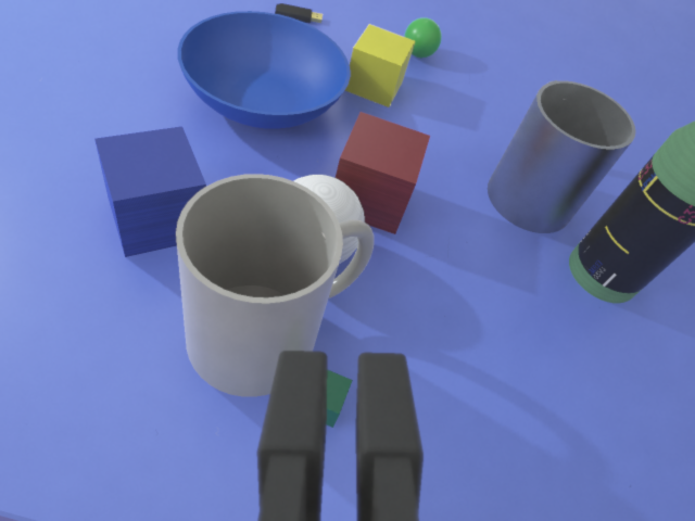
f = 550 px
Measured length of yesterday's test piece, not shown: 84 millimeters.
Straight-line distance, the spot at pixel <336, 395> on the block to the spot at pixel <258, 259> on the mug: 101 millimeters.
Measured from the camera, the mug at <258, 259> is 361 millimeters away.
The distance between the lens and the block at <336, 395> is 327 millimeters.
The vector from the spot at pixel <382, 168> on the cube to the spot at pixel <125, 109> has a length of 234 millimeters.
